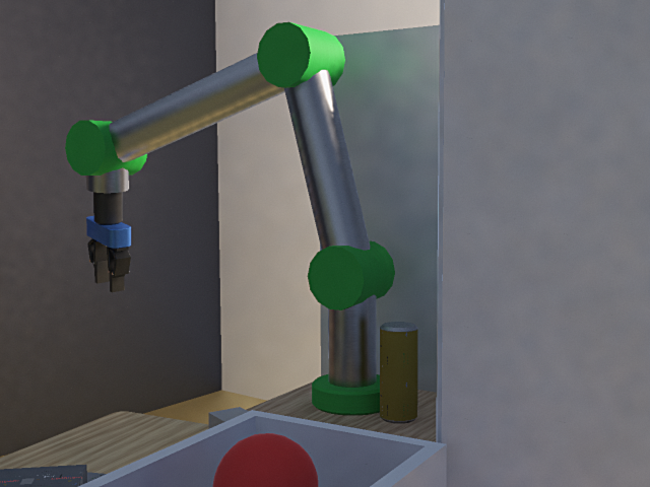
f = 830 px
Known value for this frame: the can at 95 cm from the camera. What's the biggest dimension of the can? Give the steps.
Distance from the camera = 95.0 cm, as given
Edges: (399, 322), (399, 423)
Apparent size = 423 - 322 = 101 px
Physical size = distance from the camera * apparent size / focal length = 95.0 * 101 / 830 = 11.6 cm
